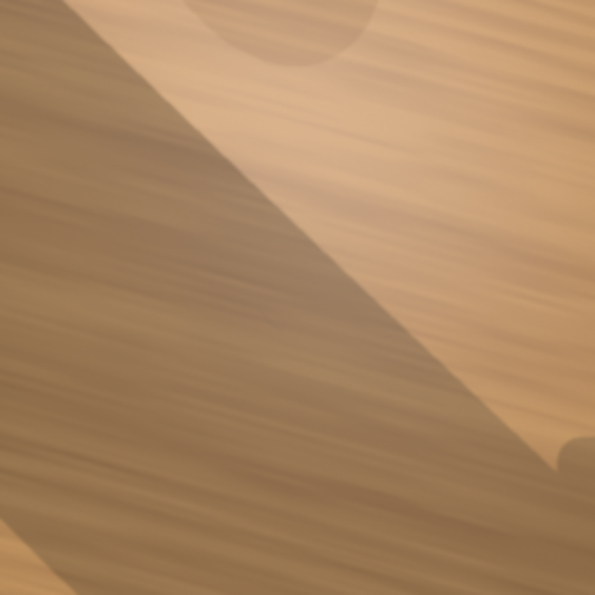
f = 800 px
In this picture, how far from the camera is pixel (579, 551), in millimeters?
Roughly 183mm.

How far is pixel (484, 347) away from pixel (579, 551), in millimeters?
That's roughly 54mm.

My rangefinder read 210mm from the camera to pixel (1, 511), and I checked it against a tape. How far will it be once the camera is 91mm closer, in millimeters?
That comes to 119mm.

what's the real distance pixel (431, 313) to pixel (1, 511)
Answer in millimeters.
I get 117mm.

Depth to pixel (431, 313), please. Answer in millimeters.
It's 191mm away.

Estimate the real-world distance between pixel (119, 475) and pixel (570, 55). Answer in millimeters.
I get 151mm.

